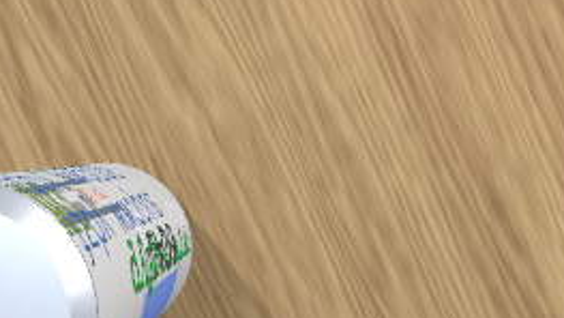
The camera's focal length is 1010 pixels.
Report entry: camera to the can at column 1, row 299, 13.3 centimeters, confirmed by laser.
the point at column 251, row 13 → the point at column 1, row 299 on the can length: 11.3 centimeters
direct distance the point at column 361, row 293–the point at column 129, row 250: 8 centimeters
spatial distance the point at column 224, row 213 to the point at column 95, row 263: 9 centimeters
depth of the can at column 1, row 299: 13.3 centimeters
